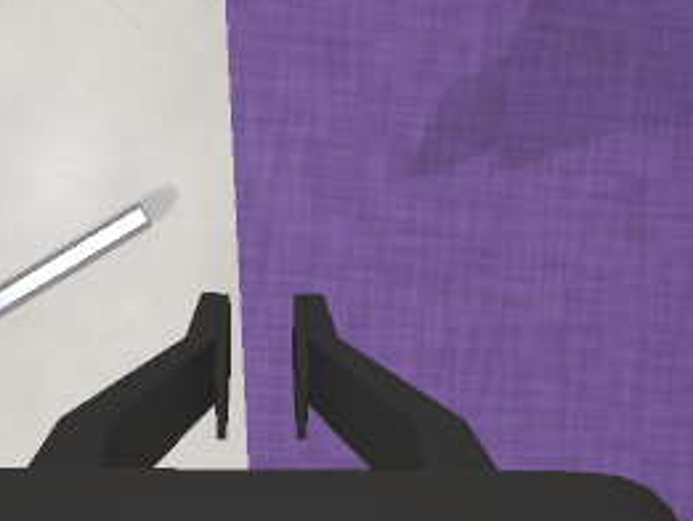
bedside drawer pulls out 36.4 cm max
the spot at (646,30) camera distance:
23.2 cm
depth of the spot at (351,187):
21.8 cm
